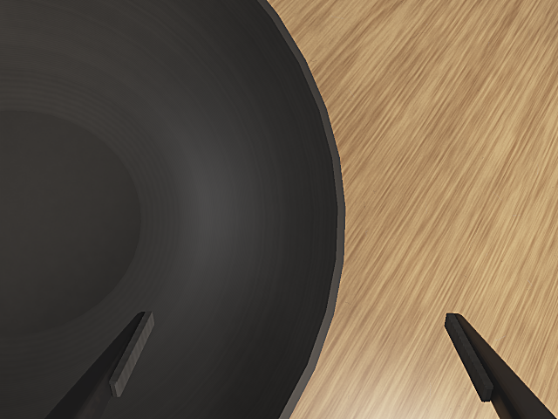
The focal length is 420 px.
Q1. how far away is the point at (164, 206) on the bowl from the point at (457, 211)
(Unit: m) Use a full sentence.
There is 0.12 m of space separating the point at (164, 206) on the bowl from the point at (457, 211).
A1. In the real scene, the point at (164, 206) on the bowl and the point at (457, 211) are separated by 0.12 m, point to point.

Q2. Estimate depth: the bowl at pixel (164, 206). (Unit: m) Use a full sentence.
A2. The bowl at pixel (164, 206) is at a depth of 0.124 m.

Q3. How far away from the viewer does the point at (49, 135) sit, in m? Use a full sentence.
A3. The range from the camera to the point at (49, 135) is 0.115 m.

